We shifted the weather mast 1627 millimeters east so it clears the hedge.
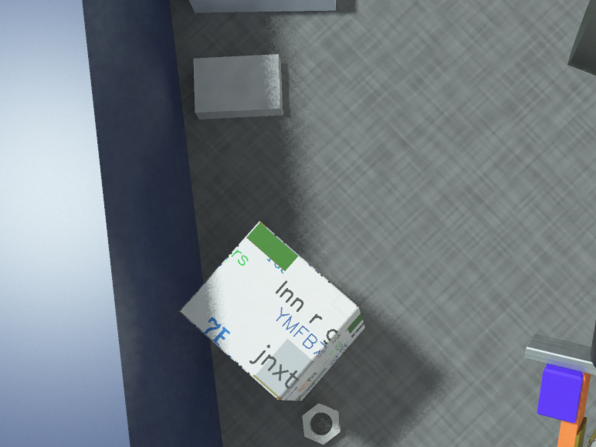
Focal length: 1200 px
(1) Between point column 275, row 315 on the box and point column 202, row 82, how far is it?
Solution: 261 millimeters
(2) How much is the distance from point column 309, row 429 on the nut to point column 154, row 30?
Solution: 302 millimeters
